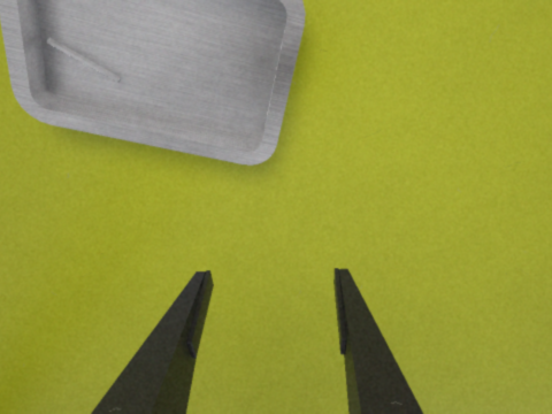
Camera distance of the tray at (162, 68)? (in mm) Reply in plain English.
Roughly 185 mm.

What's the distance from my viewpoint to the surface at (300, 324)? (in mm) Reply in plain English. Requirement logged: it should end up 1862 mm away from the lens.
Approximately 290 mm.

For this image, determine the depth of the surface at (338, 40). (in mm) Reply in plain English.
Close to 177 mm.

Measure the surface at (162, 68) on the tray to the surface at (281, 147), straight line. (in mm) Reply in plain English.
roughly 69 mm

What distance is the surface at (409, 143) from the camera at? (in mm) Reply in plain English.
Maybe 204 mm.

